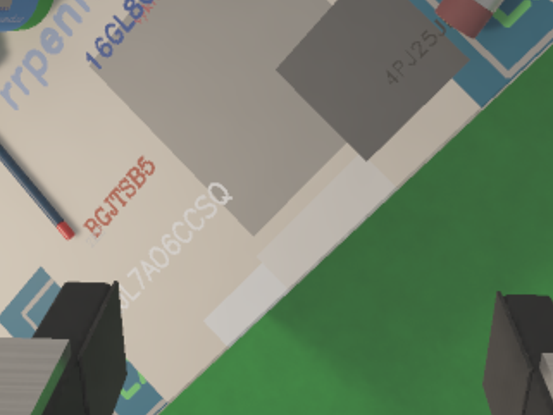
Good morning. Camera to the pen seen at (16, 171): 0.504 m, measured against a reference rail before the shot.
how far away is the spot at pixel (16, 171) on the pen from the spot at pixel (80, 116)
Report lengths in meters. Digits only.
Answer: 0.066
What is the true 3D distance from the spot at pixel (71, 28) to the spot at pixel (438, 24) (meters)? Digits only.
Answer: 0.245
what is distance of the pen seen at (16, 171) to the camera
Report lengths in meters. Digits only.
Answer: 0.504
